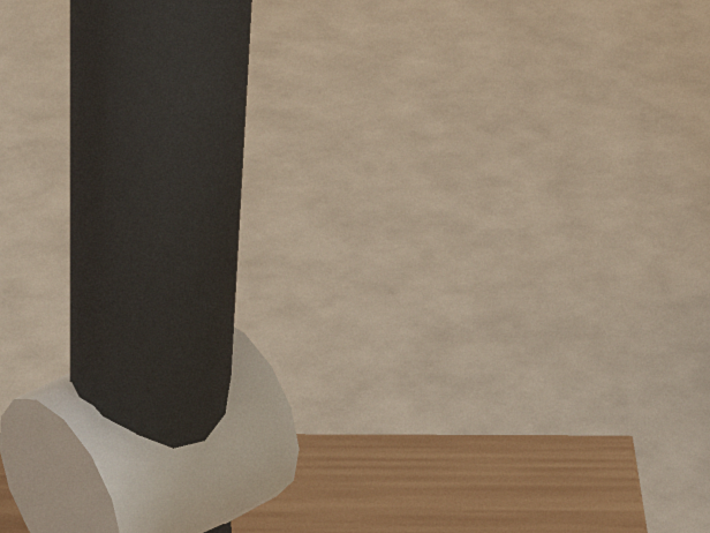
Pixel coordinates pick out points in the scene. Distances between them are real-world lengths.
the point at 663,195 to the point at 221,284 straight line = 220 cm
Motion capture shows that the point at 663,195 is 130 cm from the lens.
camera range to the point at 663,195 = 130 cm
